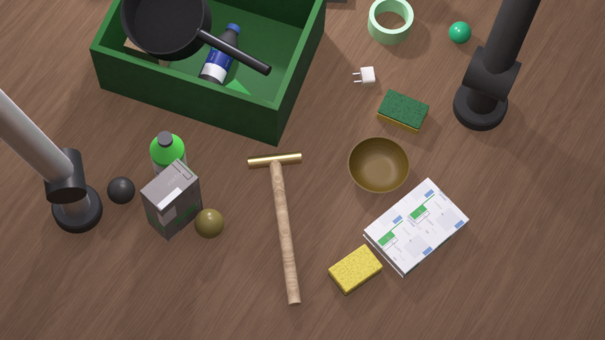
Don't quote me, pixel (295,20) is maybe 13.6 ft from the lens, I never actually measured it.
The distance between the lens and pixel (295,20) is 8.1 ft.
